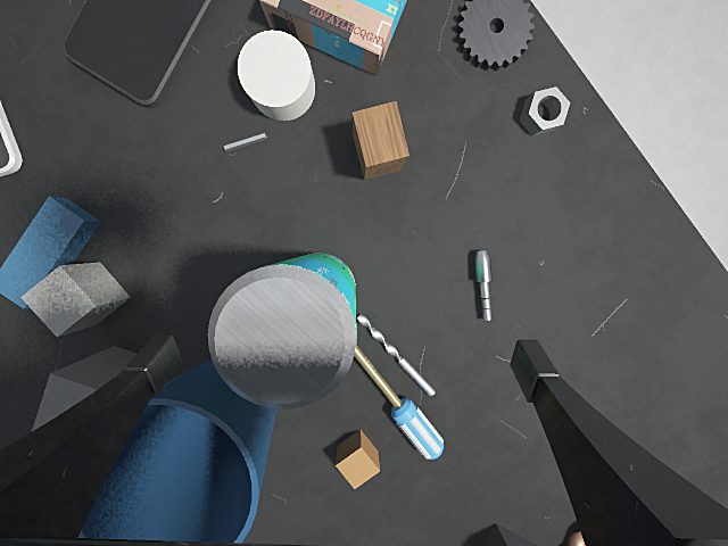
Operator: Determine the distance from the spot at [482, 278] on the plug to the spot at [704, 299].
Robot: 181mm
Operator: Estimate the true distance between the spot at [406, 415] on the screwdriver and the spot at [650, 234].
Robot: 229mm
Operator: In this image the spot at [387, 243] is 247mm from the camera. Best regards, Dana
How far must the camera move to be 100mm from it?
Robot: 147mm
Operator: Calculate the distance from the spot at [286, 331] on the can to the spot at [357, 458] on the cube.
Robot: 169mm
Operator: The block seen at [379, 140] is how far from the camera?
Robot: 199mm
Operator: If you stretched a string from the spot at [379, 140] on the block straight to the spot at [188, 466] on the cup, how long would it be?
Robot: 237mm
